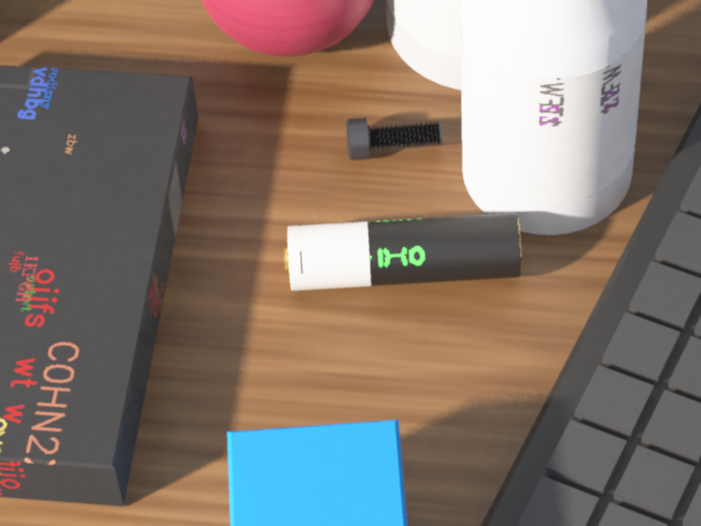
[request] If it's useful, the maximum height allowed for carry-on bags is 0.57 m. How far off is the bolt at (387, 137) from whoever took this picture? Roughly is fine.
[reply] roughly 0.7 m
